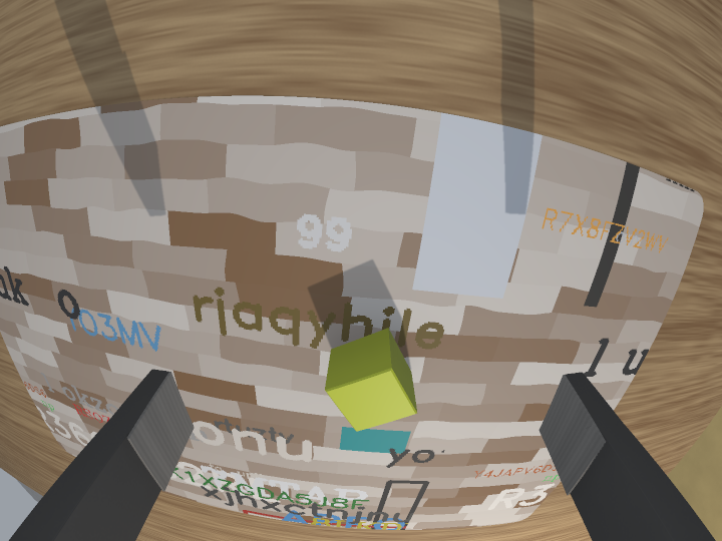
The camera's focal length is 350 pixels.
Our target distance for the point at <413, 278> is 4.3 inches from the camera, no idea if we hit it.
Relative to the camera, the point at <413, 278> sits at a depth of 4.8 inches.
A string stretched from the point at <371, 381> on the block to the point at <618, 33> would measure 6.1 inches.
